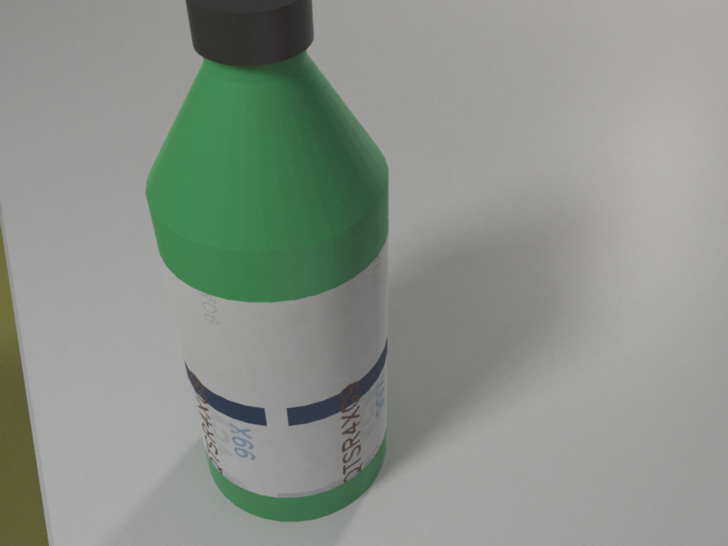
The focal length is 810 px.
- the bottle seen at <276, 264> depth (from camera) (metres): 0.21
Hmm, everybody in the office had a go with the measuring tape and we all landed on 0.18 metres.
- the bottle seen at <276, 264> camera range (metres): 0.18
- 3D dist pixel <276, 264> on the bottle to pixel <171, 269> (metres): 0.03
